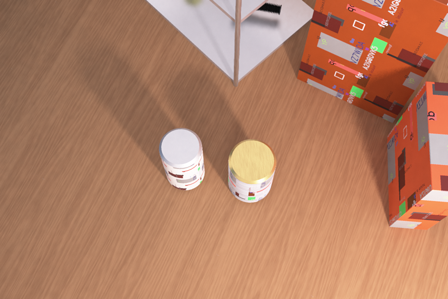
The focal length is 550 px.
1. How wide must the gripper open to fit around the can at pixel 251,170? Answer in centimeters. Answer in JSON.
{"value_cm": 7.1}
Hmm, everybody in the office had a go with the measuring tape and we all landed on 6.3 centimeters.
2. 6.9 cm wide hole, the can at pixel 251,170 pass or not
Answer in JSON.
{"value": true}
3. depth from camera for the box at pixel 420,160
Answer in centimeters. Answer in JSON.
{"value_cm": 70.3}
